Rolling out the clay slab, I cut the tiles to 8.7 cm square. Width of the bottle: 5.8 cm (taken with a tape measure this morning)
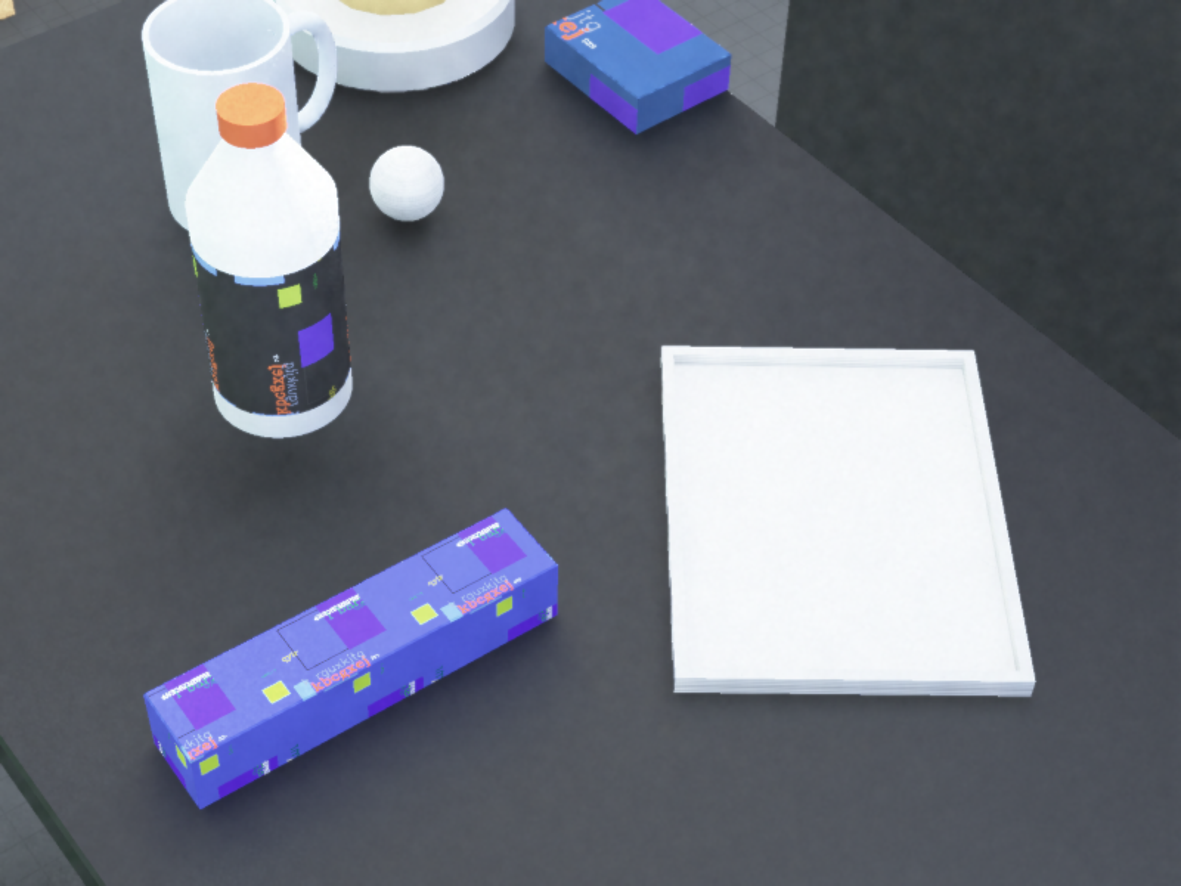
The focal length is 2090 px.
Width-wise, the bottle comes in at 5.8 cm.
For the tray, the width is 13.8 cm.
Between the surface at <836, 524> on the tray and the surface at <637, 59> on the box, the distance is 29.7 cm.
